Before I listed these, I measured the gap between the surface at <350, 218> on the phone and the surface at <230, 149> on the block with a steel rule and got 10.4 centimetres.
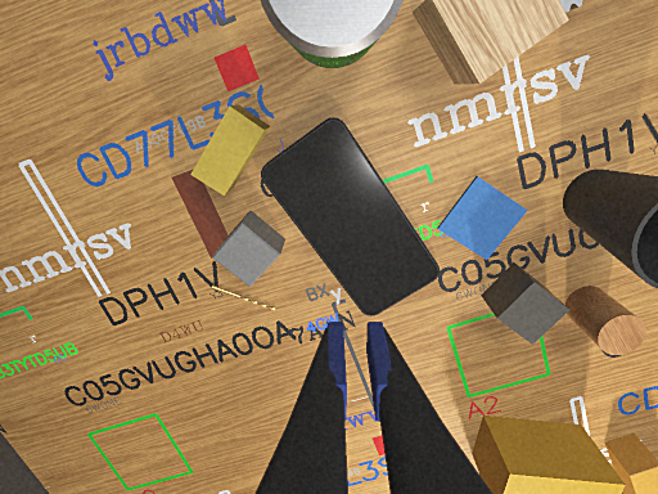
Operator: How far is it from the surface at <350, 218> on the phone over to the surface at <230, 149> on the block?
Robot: 10.4 centimetres
